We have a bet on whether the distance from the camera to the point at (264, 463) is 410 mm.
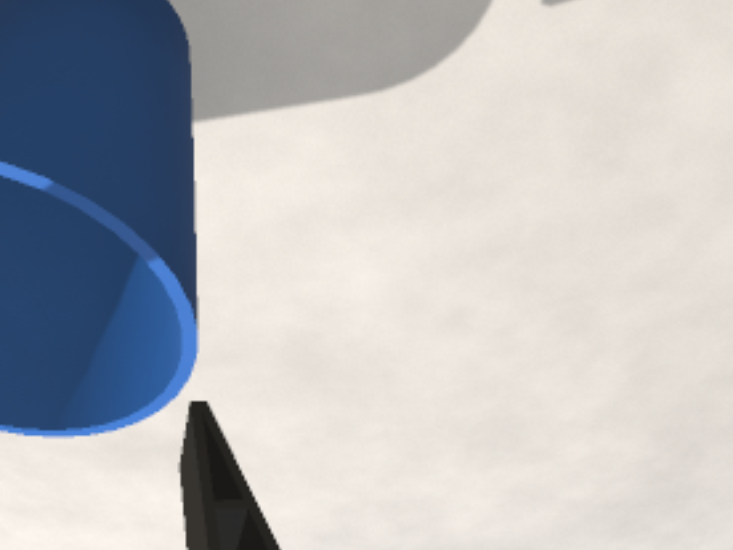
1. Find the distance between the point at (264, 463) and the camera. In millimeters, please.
388 mm
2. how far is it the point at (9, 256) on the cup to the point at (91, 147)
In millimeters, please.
83 mm
